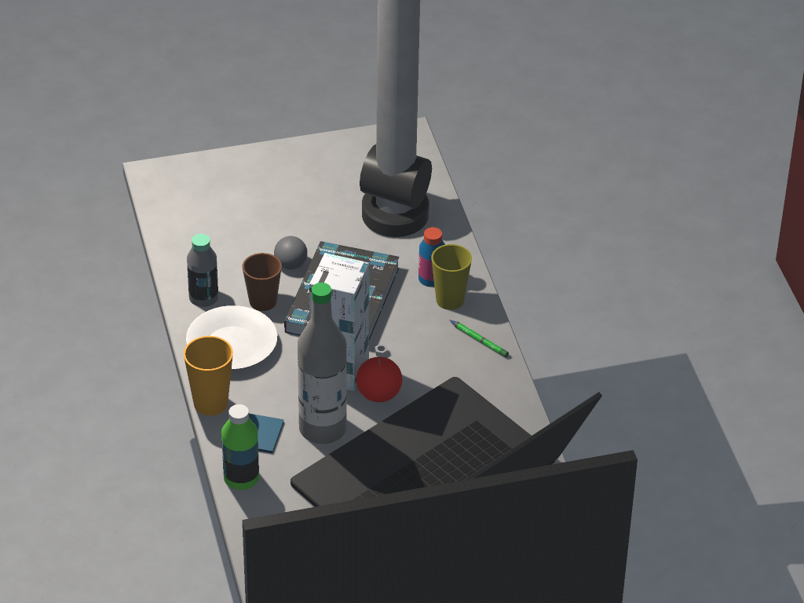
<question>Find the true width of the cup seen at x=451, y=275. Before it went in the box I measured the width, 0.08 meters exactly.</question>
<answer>0.08 meters.</answer>
